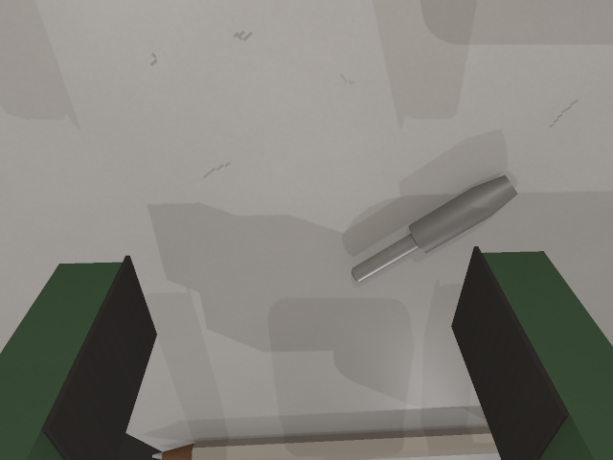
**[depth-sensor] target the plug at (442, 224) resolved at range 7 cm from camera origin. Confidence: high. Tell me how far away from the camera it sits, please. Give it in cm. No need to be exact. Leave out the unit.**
7

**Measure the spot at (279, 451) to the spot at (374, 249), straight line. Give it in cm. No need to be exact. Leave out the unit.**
7

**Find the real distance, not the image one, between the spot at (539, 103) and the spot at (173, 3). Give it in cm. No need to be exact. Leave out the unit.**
5

